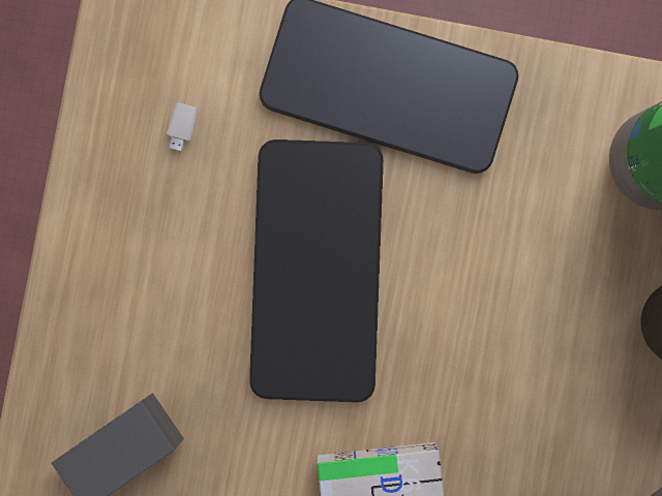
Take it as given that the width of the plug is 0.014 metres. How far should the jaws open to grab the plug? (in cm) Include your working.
Actual size = 1.4 cm (as stated)
So the width is 1.4 cm.
